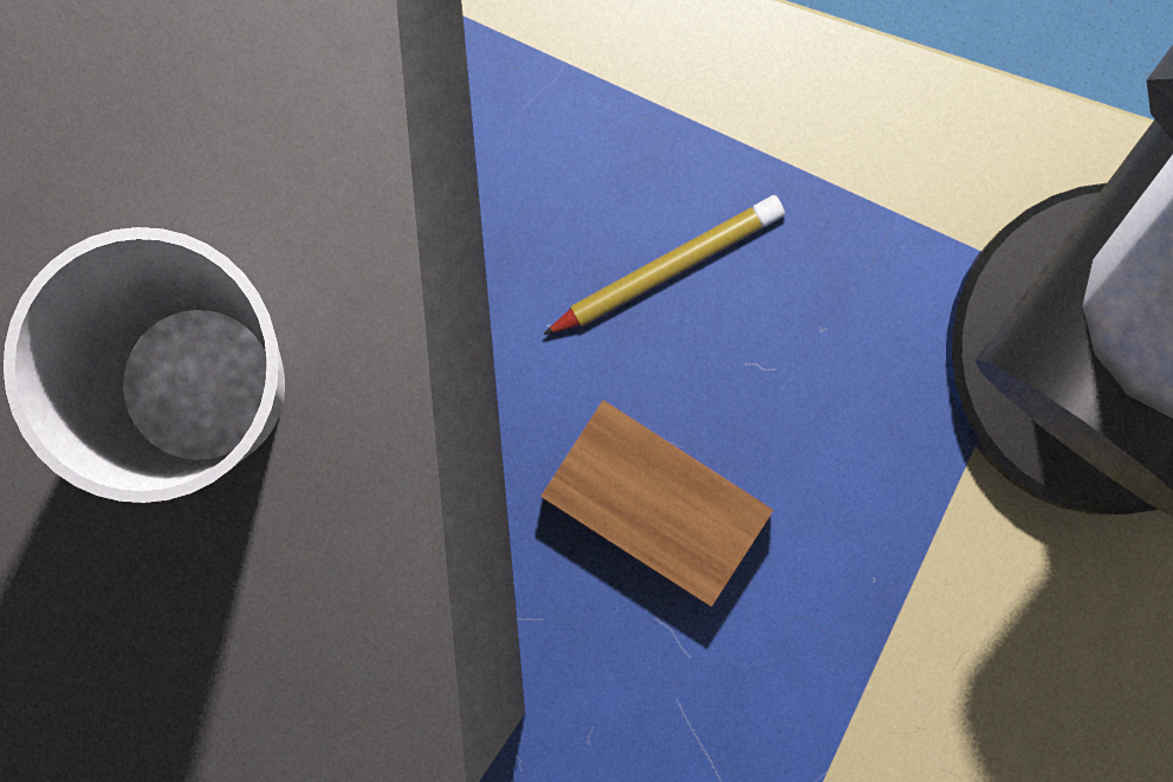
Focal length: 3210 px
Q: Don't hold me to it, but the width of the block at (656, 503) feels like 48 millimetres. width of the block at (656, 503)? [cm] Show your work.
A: Distance ≈ 136.1 cm
Edge pixels: (626, 550), (687, 455)
Size in pixels = √((687 - 626)² + (550 - 455)²) = 113 px
True size = distance · size in pixels / focal length = 136.1 · 113 / 3210 = 4.8 cm
